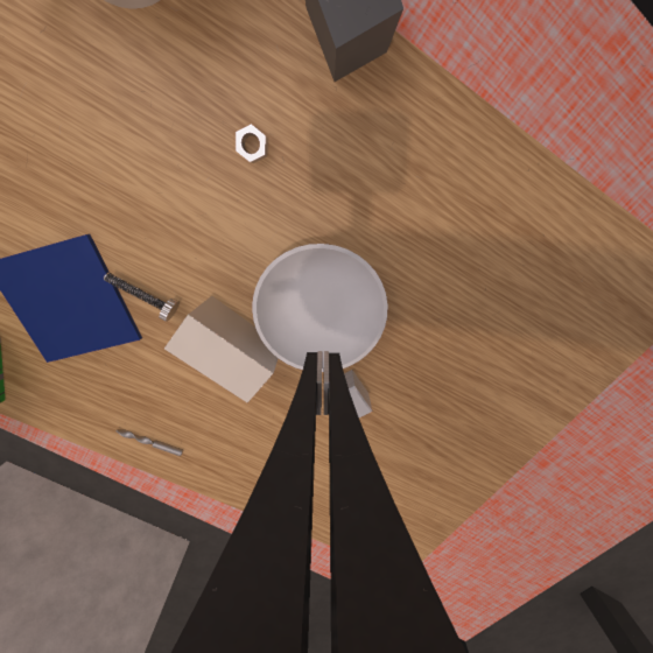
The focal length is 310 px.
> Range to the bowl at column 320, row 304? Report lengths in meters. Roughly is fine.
about 0.26 meters
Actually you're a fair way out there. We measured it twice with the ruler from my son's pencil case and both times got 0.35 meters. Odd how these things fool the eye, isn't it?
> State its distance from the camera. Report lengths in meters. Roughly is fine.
0.35 meters
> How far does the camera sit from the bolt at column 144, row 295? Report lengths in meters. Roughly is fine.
about 0.34 meters
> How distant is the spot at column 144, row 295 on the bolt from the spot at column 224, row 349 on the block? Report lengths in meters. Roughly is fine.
about 0.11 meters
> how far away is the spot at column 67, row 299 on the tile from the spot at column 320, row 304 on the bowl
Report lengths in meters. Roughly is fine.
about 0.28 meters
